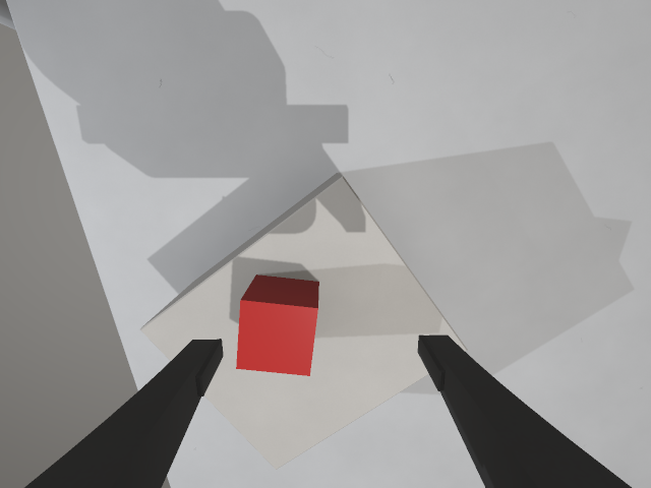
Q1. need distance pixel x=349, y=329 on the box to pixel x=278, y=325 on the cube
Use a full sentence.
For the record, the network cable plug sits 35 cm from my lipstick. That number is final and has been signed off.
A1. Measured point to point, pixel x=349, y=329 on the box and pixel x=278, y=325 on the cube are 5 cm apart.

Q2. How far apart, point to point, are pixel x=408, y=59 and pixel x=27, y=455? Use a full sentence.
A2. The direct distance between pixel x=408, y=59 and pixel x=27, y=455 works out to 181 cm.

